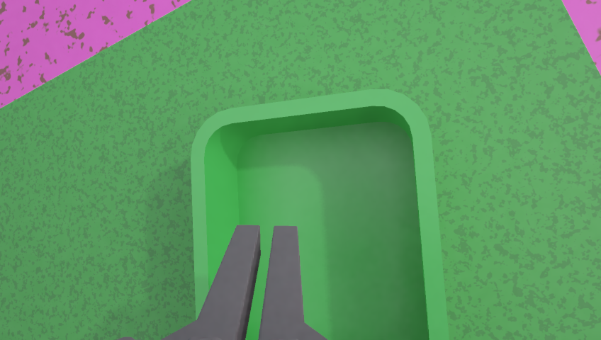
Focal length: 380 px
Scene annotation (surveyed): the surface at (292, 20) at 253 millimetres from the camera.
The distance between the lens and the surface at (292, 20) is 253 millimetres.
